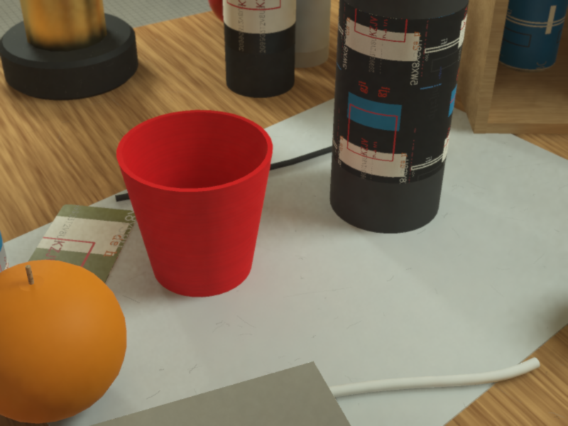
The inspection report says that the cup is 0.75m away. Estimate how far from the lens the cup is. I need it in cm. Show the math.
Distance = 75.0 cm (given)
There's nothing to calculate: the depth is 75.0 cm.
